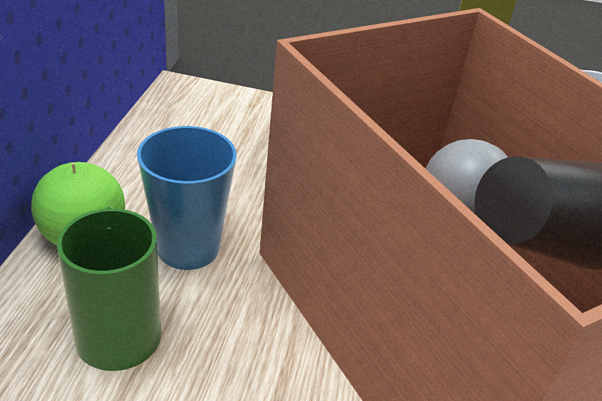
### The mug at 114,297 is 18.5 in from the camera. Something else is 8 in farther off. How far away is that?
26.5 in

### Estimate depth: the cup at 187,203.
21.7 in

